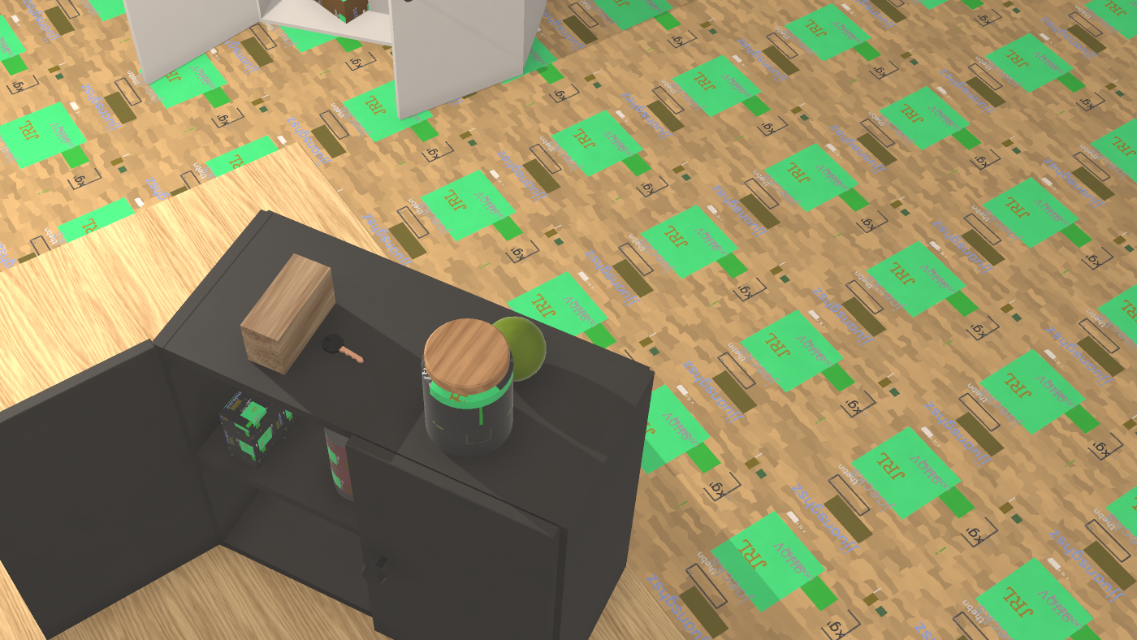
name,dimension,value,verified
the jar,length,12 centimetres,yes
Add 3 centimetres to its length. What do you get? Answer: 15 centimetres
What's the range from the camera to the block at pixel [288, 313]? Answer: approximately 126 centimetres
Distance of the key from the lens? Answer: approximately 130 centimetres
